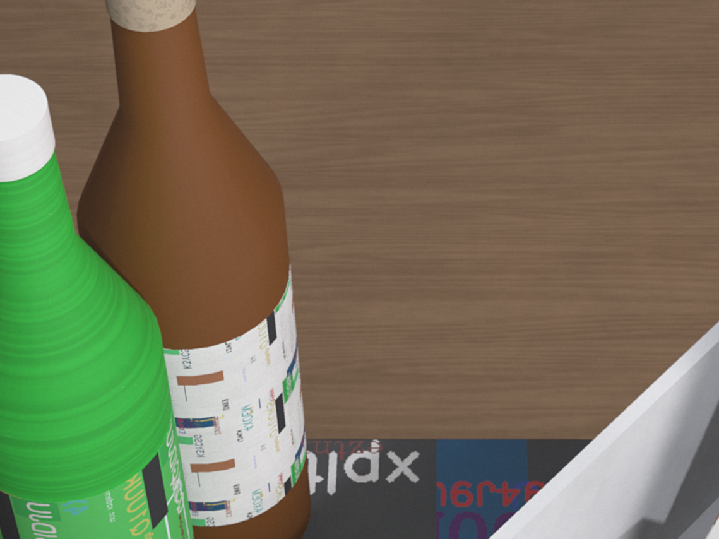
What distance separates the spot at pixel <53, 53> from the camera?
I'd say 2129 millimetres.
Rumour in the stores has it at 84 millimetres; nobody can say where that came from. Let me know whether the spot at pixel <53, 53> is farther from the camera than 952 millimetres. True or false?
True
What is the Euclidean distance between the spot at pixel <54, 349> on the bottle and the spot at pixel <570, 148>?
Roughly 1348 millimetres in a straight line.
